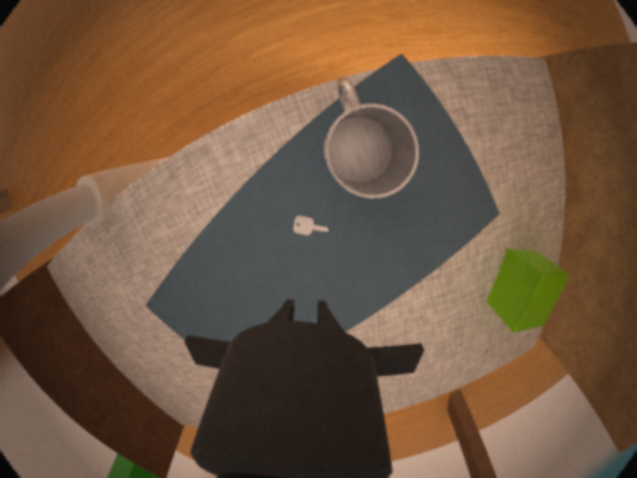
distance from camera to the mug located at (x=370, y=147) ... 10 inches
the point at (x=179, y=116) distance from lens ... 33.8 inches
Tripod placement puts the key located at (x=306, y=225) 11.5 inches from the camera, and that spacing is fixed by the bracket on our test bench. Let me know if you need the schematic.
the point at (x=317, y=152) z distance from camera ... 10.3 inches
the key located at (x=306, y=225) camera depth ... 11.5 inches
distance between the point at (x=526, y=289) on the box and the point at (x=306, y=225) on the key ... 13.4 inches
